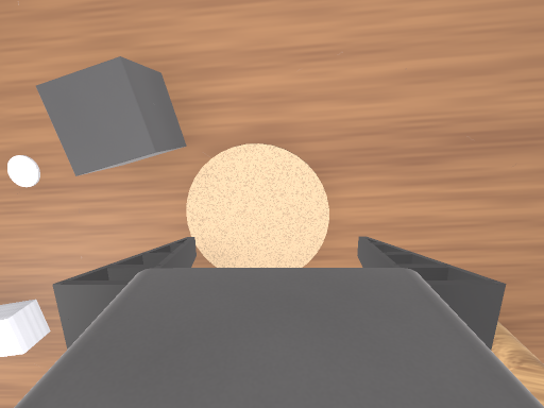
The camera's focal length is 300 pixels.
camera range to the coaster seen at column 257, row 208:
0.202 m
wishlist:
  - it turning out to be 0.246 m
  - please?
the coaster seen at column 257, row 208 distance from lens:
0.202 m
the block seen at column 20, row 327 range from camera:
0.22 m
